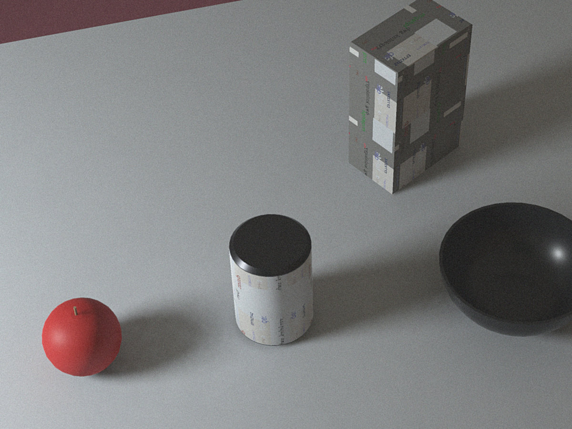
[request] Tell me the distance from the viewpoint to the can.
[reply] 44 inches
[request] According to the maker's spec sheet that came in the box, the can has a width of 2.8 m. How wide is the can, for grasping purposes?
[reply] About 2.8 inches, going by the photo. Is 2.8 m a typo?
